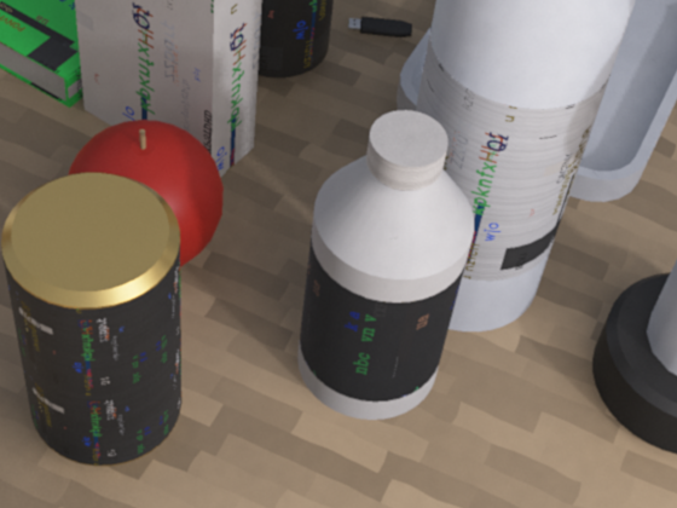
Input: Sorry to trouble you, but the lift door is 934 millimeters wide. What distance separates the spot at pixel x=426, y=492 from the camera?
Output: Around 564 millimeters
